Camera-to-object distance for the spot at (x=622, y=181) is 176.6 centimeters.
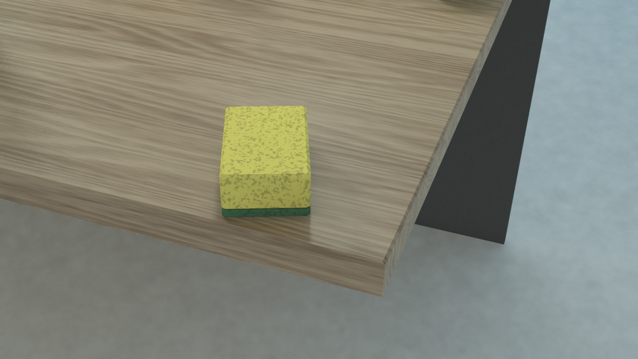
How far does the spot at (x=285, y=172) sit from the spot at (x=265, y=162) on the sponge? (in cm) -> 1.5 centimeters
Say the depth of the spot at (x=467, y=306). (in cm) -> 144 centimeters
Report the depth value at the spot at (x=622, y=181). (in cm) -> 176.6 centimeters
